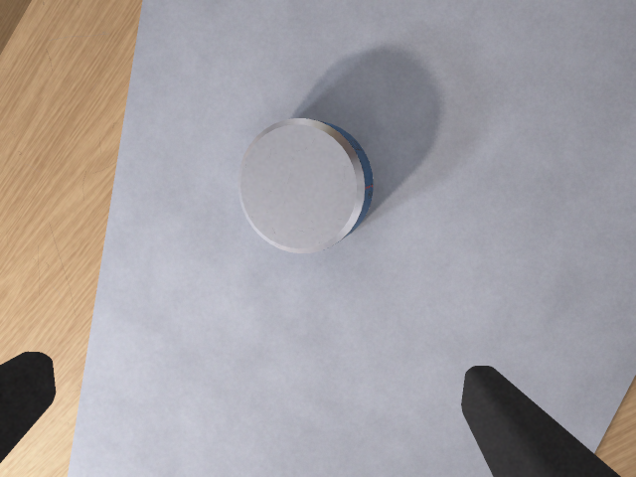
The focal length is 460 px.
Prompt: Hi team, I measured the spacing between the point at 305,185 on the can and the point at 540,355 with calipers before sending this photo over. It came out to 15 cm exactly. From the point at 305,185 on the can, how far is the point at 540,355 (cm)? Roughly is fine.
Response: 15 cm

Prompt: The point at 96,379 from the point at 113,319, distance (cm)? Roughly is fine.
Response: About 5 cm

